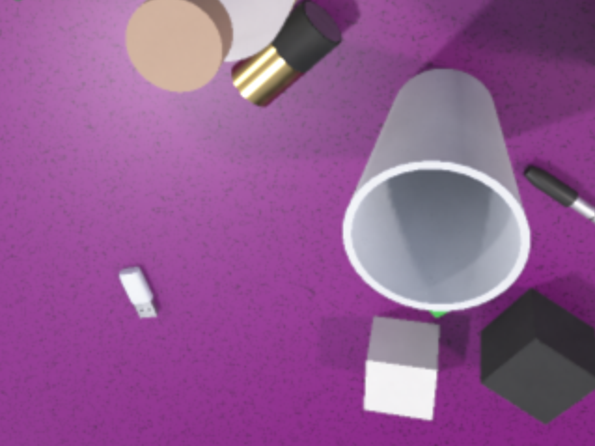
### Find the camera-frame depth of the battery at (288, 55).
375 mm

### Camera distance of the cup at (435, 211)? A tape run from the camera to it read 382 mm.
382 mm

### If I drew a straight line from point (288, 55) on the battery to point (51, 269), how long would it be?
231 mm

